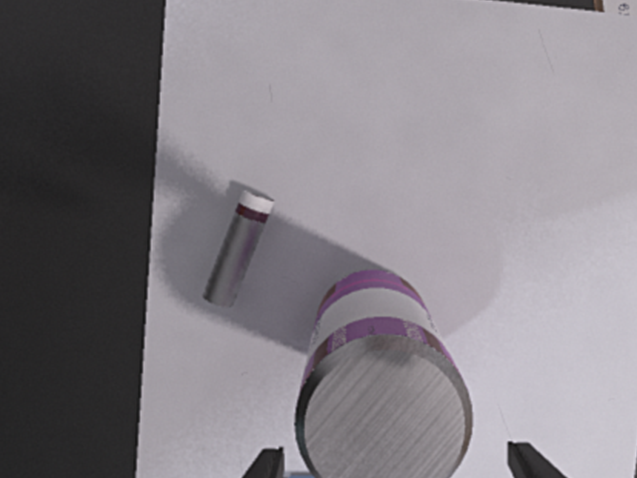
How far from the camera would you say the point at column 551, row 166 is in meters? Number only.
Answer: 0.288
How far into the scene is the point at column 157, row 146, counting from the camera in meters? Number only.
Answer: 0.302
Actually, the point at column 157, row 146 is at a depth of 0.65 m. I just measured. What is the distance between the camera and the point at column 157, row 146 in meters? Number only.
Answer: 0.65
